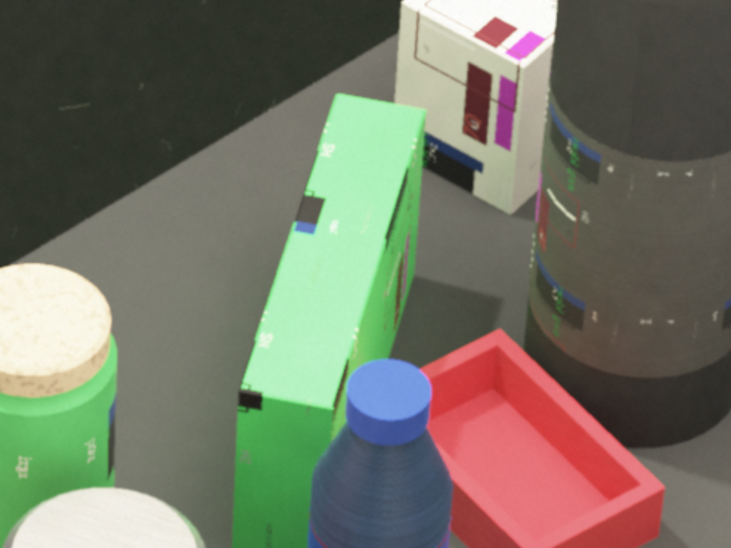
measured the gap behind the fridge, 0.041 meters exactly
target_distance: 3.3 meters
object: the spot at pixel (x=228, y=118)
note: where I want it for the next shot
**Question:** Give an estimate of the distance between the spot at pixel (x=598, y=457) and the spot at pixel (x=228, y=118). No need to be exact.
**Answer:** approx. 0.8 meters

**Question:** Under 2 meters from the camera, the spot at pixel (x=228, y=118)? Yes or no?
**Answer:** no

